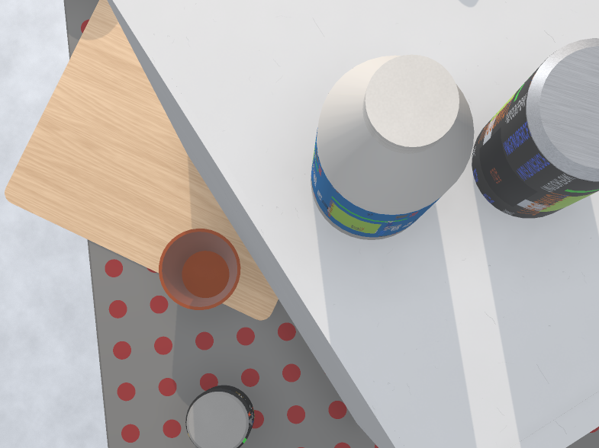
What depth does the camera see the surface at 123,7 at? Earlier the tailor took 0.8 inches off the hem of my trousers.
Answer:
22.2 inches
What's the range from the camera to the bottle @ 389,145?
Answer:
14.9 inches
